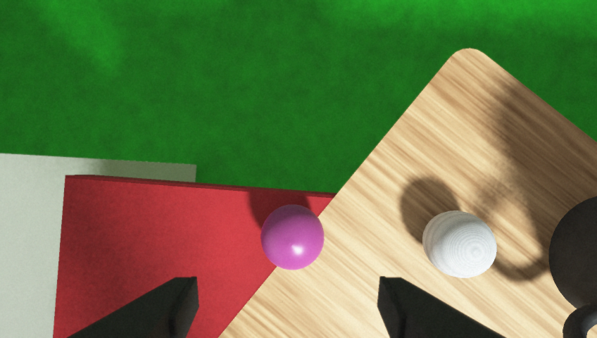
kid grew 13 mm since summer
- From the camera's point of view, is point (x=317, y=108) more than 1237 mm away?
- No.
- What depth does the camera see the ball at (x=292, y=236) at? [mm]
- About 163 mm.
